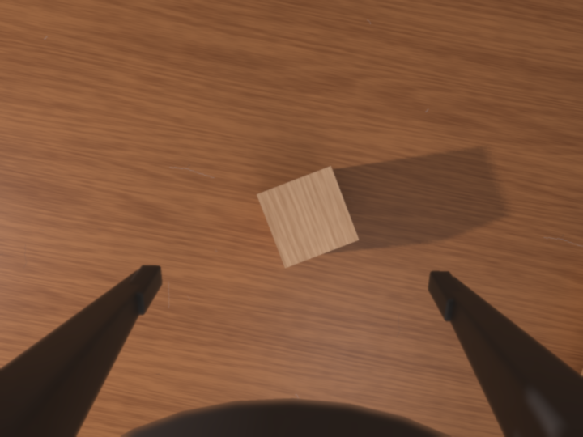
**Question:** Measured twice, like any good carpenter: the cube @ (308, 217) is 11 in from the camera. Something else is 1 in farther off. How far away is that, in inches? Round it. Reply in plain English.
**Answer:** It works out to 12 in.

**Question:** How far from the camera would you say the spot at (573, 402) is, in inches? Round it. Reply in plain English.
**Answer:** The camera is 4 in from the spot at (573, 402).

